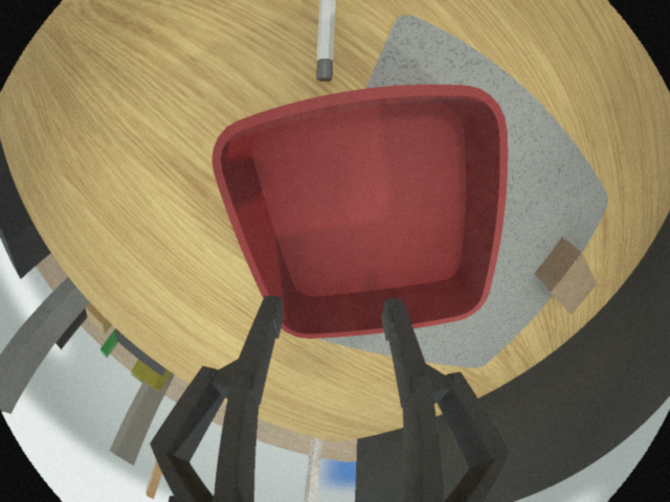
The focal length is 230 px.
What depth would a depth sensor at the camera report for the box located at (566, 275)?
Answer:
Roughly 129 millimeters from the viewpoint.
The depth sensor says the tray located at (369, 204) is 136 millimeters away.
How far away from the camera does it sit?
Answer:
Based on your figure, 136 millimeters.
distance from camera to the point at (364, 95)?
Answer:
The camera is 74 millimeters from the point at (364, 95).
